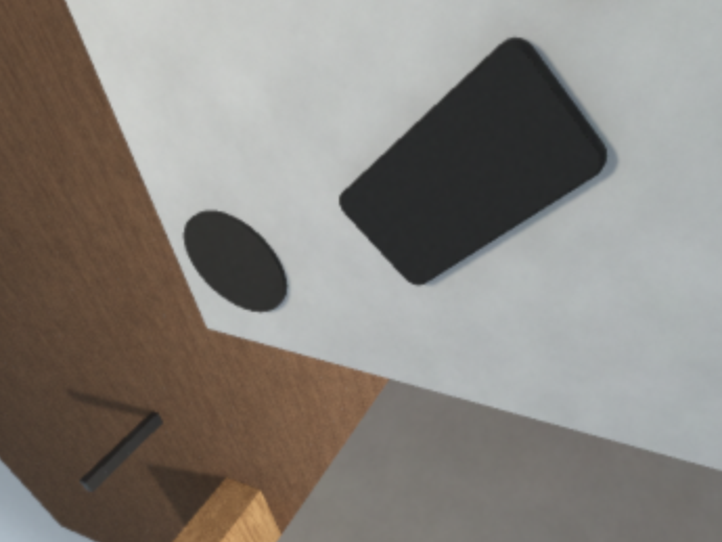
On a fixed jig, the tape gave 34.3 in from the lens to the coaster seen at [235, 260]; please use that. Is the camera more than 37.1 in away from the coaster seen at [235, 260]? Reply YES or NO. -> NO
